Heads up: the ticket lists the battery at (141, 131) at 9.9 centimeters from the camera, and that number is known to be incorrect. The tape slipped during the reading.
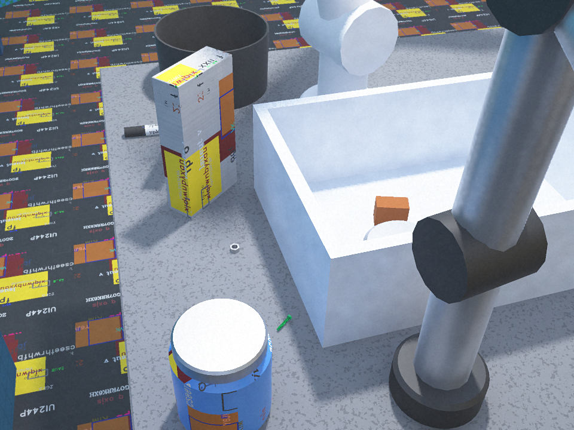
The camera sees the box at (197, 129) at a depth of 68.1 centimeters.
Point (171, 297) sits 64.7 centimeters from the camera.
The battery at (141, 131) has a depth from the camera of 86.4 centimeters.
